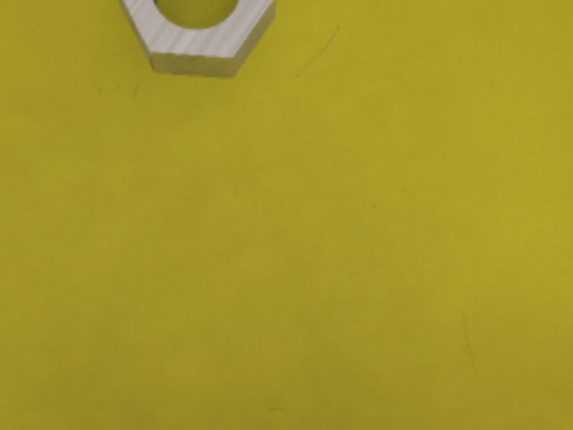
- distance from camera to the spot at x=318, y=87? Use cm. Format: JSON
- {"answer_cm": 28.7}
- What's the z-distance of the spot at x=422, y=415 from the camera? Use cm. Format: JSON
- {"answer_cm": 27.4}
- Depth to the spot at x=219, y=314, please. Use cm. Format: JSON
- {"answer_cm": 27.6}
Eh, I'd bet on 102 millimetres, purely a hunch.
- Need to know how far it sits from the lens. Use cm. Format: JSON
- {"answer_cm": 27.6}
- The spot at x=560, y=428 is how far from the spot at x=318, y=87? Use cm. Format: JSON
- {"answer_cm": 10}
